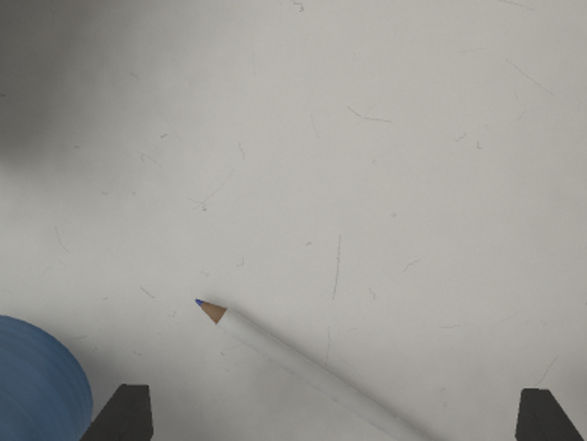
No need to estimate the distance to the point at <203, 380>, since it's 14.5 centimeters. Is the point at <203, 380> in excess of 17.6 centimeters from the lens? No.
